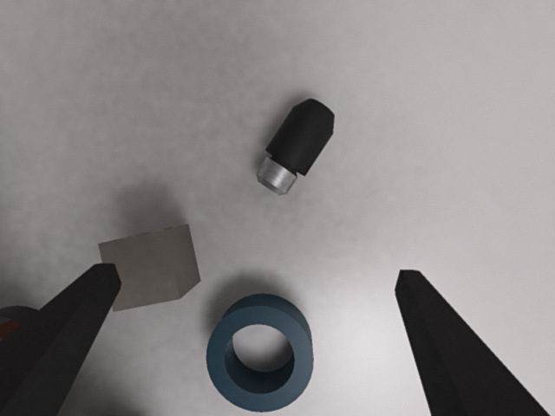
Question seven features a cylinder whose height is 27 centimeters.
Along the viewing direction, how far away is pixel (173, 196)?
approximately 17 centimeters
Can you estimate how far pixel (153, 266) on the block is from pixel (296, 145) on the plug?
approximately 8 centimeters
